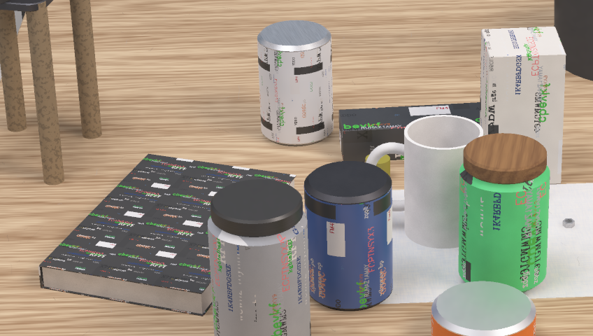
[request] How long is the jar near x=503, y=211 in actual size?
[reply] About 0.13 m.
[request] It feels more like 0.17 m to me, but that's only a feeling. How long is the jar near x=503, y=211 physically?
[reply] About 0.13 m.
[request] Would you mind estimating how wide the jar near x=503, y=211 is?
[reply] About 0.08 m.
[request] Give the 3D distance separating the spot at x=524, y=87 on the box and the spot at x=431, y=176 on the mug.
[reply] About 0.15 m.
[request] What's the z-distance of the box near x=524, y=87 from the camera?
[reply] About 1.69 m.
